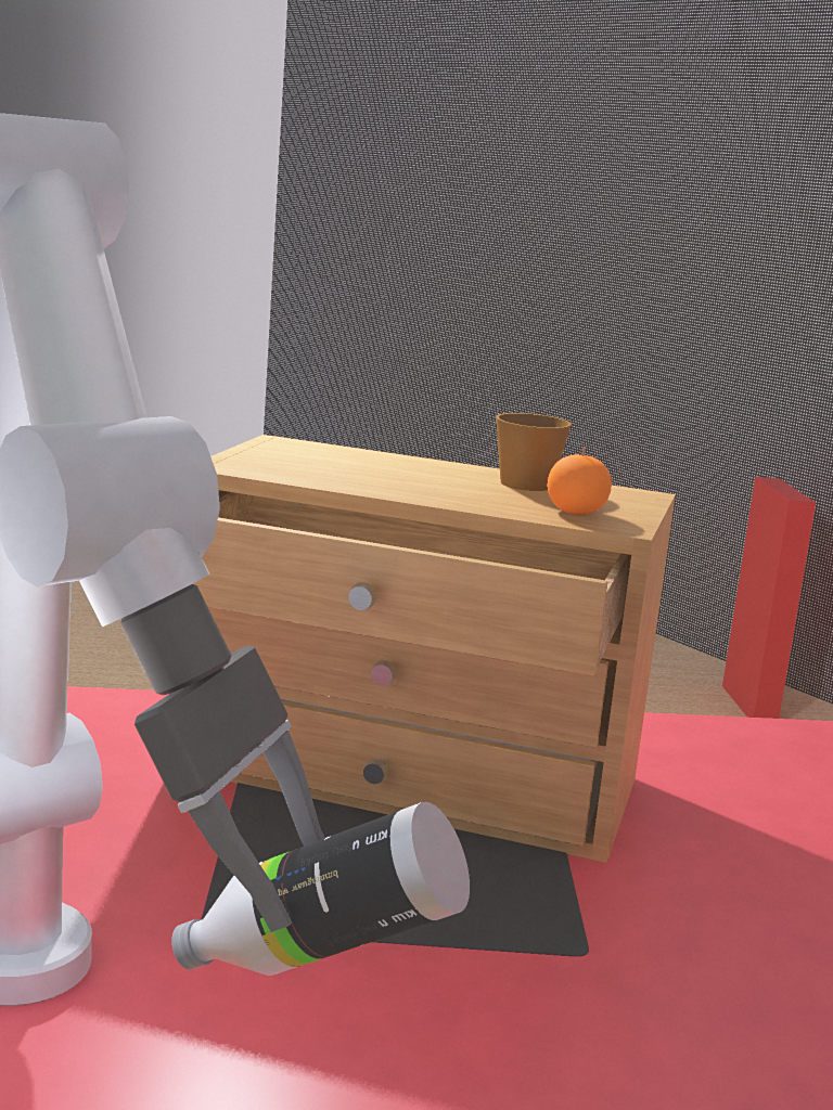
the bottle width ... 67 mm.
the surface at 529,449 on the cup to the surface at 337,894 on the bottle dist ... 805 mm.
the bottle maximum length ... 202 mm.
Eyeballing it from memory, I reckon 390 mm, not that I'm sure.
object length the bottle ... 202 mm.
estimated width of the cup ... 71 mm.
